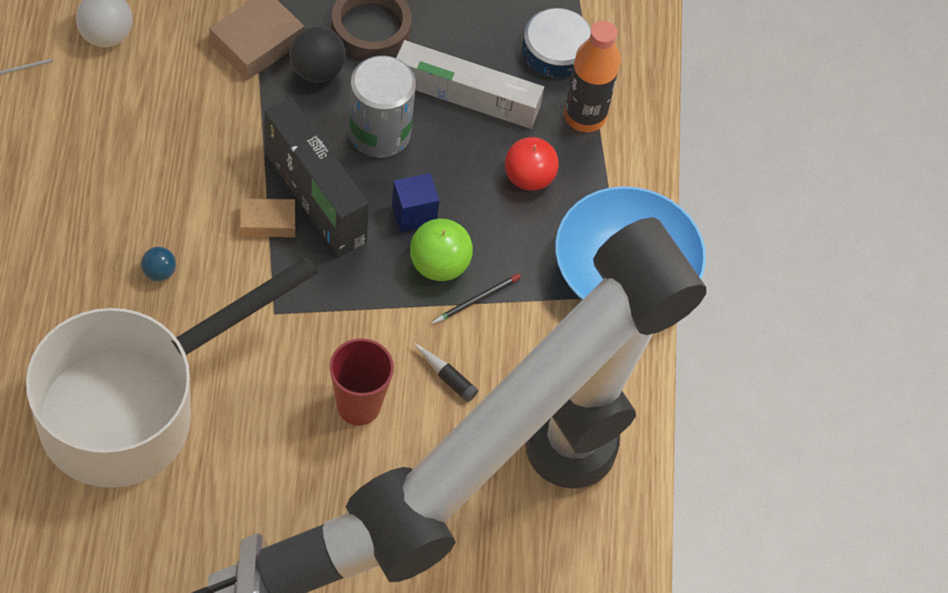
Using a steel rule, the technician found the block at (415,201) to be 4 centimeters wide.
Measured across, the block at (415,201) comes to 4 centimeters.
